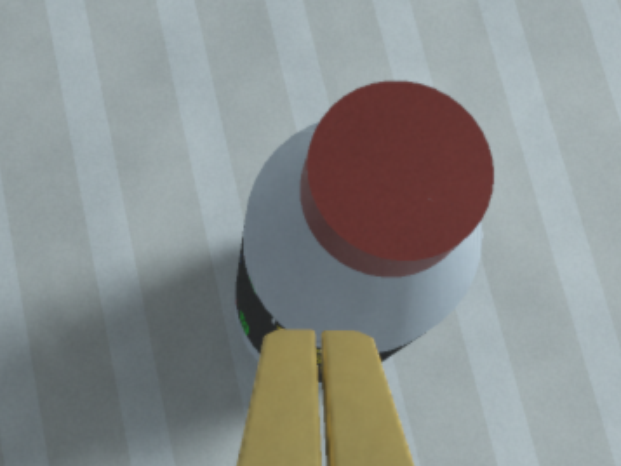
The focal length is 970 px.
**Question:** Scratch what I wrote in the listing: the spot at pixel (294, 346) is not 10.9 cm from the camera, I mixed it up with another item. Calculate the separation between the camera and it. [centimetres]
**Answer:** 10.2 cm.

